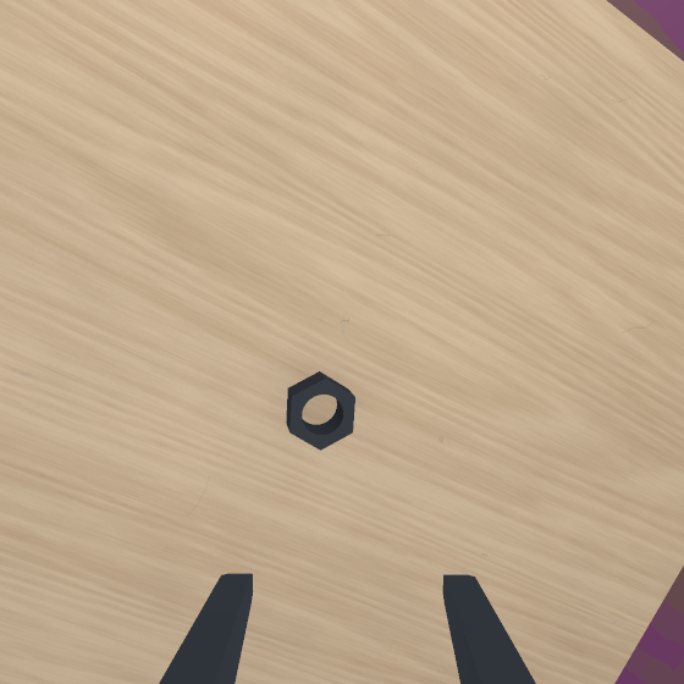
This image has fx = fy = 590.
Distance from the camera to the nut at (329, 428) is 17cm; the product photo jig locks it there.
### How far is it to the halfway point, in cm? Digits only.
8.5

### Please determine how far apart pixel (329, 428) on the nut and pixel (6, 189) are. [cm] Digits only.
10.5

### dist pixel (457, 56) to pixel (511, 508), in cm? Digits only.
14

